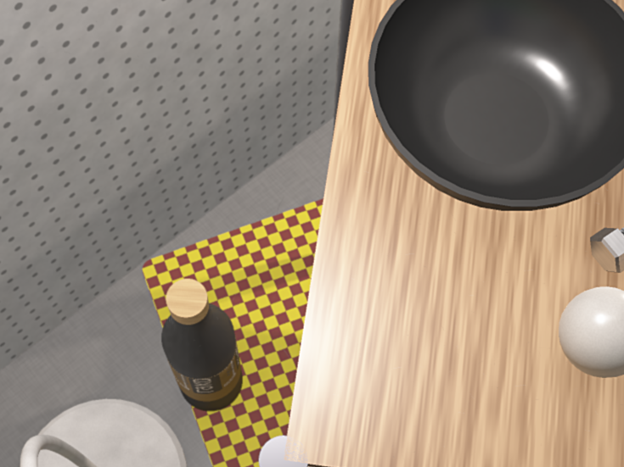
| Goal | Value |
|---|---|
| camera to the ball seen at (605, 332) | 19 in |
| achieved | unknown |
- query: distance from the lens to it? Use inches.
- about 16.8 in
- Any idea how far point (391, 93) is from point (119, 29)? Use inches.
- about 35.8 in
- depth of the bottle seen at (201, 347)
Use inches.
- about 31.6 in
